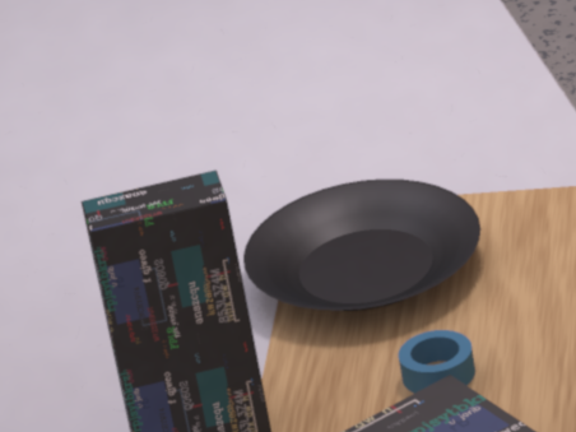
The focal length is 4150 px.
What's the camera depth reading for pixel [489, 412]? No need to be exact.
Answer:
roughly 2.6 m
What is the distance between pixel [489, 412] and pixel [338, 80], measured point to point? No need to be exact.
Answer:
roughly 0.5 m
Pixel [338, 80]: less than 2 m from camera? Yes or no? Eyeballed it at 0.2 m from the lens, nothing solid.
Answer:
no
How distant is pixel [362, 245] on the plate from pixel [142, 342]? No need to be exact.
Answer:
roughly 0.3 m
